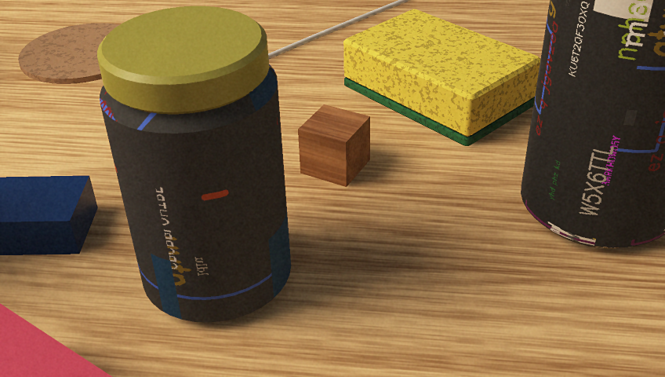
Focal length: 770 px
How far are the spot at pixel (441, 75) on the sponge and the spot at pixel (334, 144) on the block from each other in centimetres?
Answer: Roughly 8.5 cm in a straight line.
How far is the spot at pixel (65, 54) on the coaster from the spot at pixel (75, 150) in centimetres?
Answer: The distance is about 12.1 cm.
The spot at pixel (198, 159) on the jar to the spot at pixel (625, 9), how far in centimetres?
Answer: Somewhere around 17.2 cm.
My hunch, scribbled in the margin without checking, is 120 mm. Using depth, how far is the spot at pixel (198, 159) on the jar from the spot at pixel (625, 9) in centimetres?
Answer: The distance is about 17.2 cm.
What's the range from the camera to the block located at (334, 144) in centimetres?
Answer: Depth: 40.1 cm.
